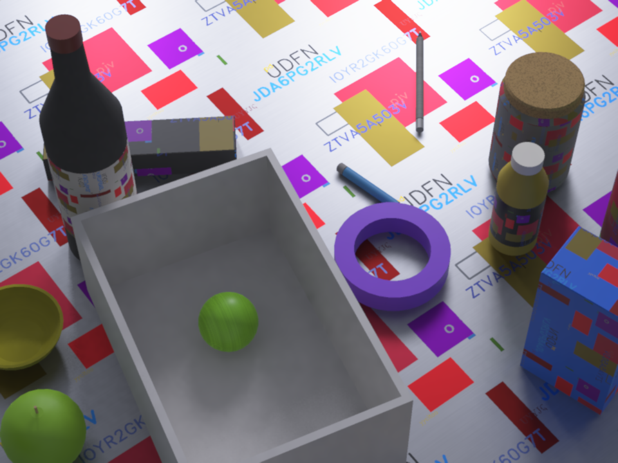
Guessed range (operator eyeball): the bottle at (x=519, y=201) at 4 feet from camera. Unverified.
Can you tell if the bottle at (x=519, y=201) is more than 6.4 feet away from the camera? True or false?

False

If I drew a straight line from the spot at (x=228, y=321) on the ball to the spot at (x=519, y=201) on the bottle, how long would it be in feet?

1

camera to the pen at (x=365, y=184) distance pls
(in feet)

4.8

